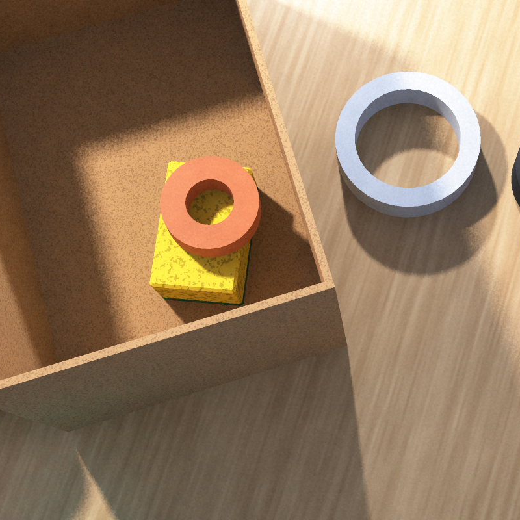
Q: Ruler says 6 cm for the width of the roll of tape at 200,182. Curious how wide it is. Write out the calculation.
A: Actual size: about 6.0 cm, as given
There's nothing to calculate: the width is 6.0 cm.
